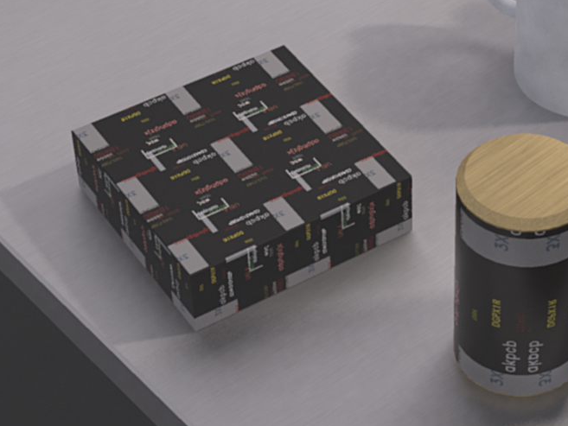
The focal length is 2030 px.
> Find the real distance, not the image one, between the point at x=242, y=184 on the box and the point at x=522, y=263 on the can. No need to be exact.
19 cm
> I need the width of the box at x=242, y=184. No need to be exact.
14 cm
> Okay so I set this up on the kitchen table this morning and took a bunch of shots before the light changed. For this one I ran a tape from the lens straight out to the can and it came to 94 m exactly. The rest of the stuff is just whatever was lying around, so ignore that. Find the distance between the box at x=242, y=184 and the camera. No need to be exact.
105 cm
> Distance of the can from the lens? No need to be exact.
I think there's been a mix-up: it looks like 94 cm, not 94 m.
